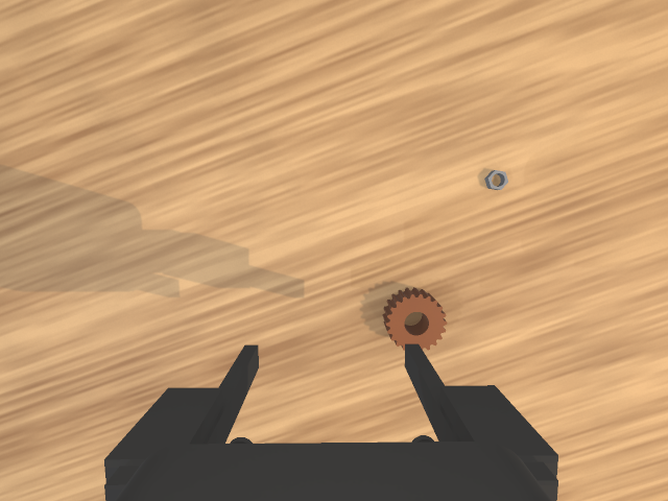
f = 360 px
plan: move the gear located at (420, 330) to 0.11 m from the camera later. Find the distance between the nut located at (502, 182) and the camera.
0.196 m.
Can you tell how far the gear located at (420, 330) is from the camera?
0.199 m.
